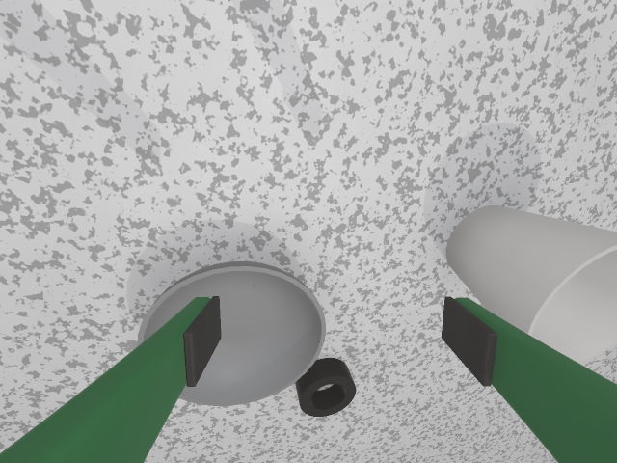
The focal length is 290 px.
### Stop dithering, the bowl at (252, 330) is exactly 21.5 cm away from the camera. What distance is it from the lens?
21.5 cm

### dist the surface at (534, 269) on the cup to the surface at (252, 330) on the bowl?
18.1 cm

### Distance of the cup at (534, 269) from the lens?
15.4 cm

